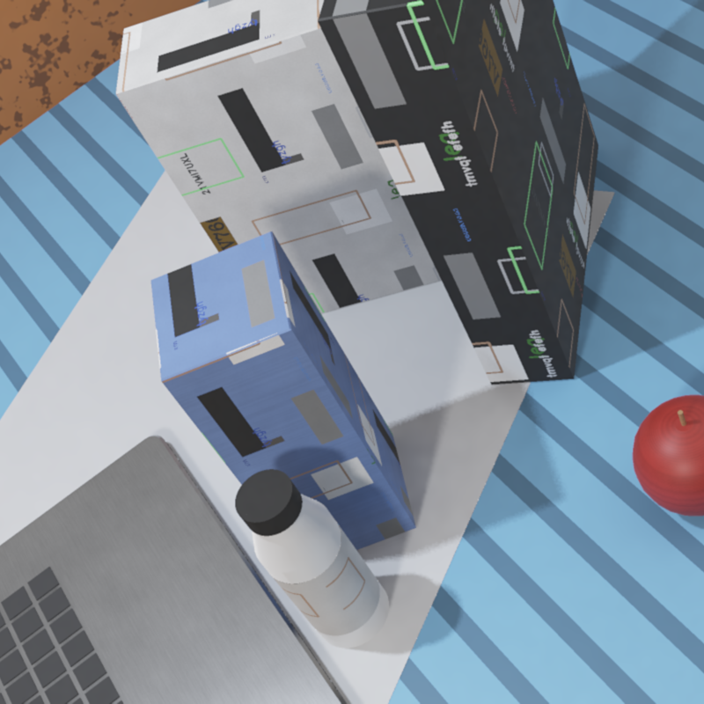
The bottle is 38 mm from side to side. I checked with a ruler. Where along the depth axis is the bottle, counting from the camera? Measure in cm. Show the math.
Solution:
Physical span = 3.8 cm (from the question)
Edges: (278, 583), (343, 531)
Span in the image = √((343 - 278)² + (583 - 531)²) = 83 px
Focal length ≈ 1380 px
Distance from the camera = focal length × physical span / span in the image = 1380 × 3.8 / 83 = 63.2 cm
